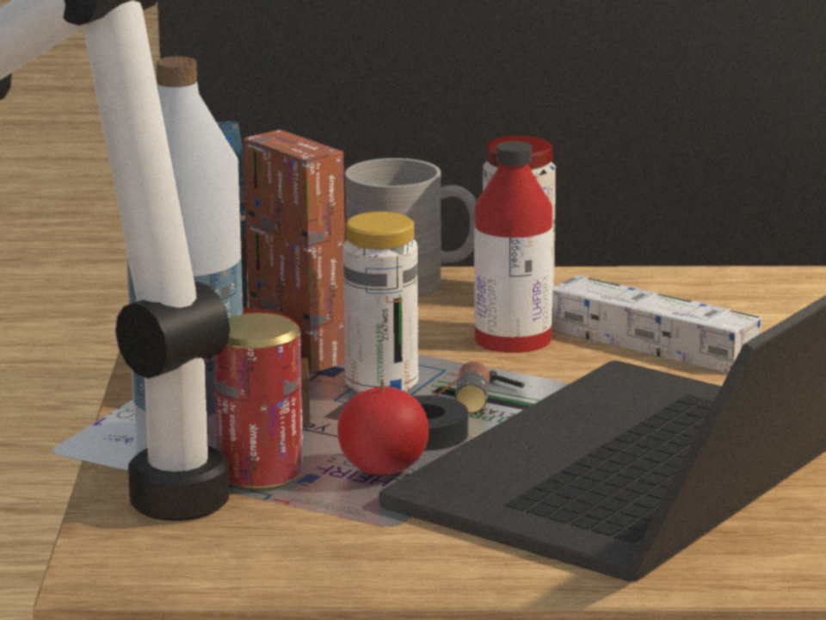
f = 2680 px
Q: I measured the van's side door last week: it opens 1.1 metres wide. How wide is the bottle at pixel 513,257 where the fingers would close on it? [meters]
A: 0.07 metres.
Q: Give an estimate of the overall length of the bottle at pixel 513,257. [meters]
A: 0.18 metres.
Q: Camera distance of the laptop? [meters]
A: 2.06 metres.
